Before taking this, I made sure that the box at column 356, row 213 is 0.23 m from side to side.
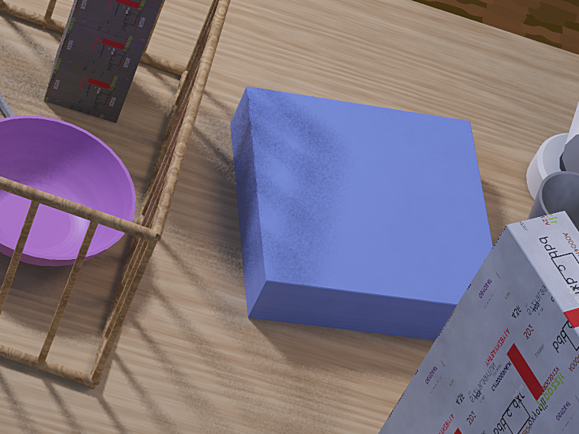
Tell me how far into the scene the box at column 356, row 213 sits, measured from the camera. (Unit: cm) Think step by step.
Physical span = 23.0 cm (from the question)
Endpoints: (237, 200), (489, 231)
Span in the image = sqrt((489 - 237)^2 + (231 - 200)^2) = 254 px
Focal length: about 2140 px
Distance from the camera = focal length * physical span / span in the image = 2140 * 23.0 / 254 = 193.8 cm
